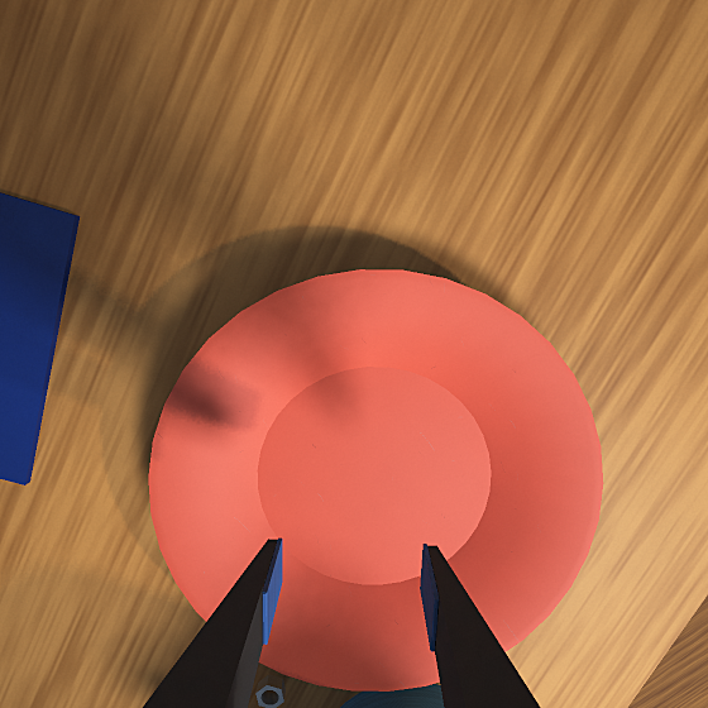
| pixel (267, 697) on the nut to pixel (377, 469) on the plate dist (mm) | 101 |
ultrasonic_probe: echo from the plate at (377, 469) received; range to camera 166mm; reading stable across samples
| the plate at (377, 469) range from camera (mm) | 166 |
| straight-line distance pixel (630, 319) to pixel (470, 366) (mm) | 57 |
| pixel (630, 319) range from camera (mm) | 161 |
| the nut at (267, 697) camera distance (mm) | 185 |
